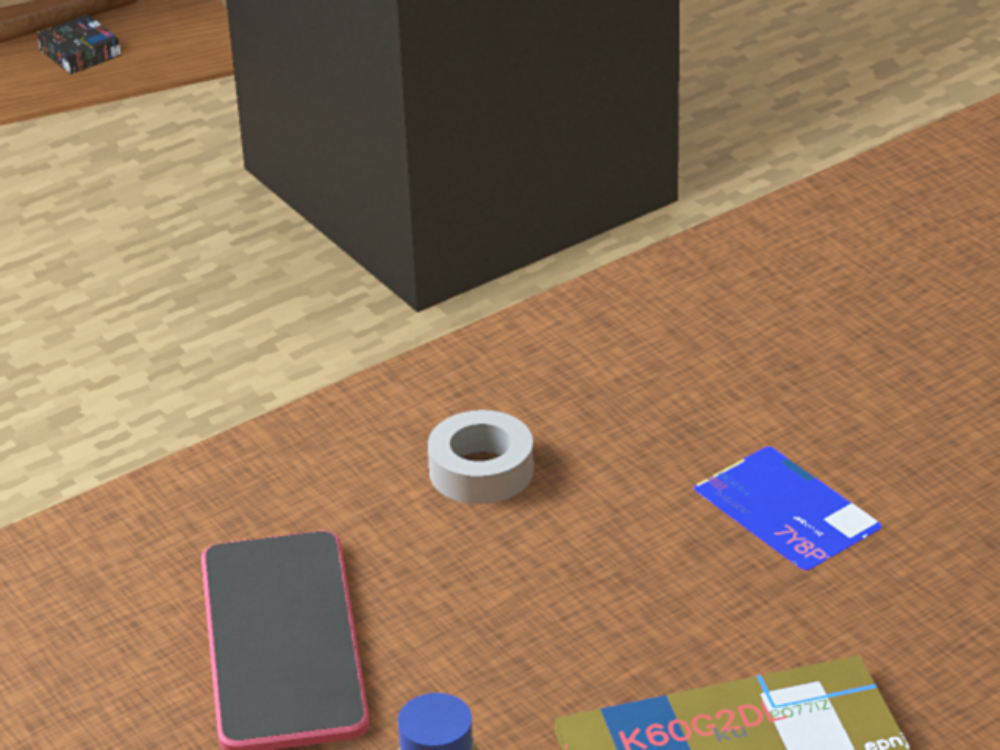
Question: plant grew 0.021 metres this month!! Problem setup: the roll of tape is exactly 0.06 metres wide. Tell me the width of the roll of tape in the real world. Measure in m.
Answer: 0.06 metres

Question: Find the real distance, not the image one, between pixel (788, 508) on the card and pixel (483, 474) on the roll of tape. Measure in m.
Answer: 0.18 metres

